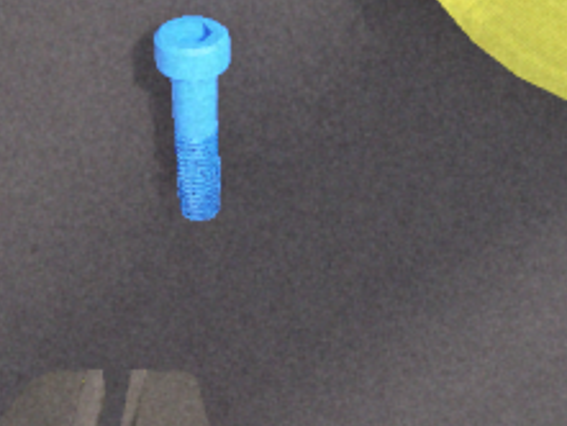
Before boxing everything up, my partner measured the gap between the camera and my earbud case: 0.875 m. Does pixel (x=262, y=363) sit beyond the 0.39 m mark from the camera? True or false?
False.
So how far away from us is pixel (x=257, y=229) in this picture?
About 0.222 m.
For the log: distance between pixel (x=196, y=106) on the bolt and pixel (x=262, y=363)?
About 0.104 m.
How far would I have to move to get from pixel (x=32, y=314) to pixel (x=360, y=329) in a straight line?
About 0.096 m.
